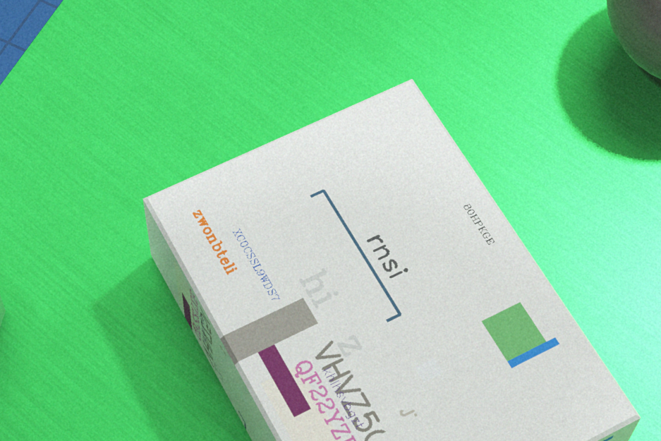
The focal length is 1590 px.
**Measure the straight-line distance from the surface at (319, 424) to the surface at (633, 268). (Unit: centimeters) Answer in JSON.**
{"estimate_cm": 8.9}

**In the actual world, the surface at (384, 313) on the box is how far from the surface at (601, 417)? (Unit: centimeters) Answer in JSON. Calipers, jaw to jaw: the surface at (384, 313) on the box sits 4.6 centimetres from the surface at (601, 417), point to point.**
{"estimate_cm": 4.6}

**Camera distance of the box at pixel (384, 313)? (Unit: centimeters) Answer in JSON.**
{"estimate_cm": 31.4}

